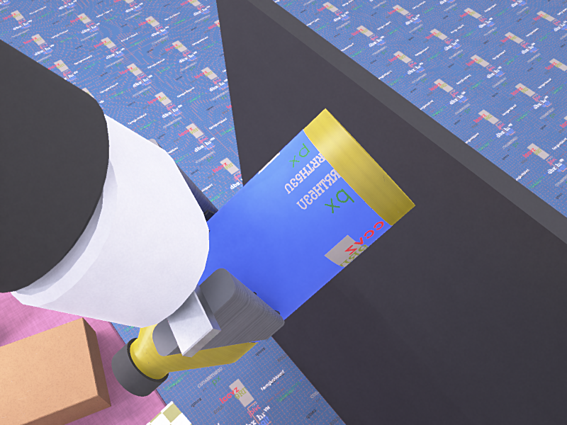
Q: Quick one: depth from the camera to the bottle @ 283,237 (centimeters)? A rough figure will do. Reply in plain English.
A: Looks like 24 cm.
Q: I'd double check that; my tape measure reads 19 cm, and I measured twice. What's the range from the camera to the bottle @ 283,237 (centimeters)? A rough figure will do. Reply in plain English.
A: It's 19 cm away.
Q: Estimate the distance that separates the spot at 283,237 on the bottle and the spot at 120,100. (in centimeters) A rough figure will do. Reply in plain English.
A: I get 147 cm.
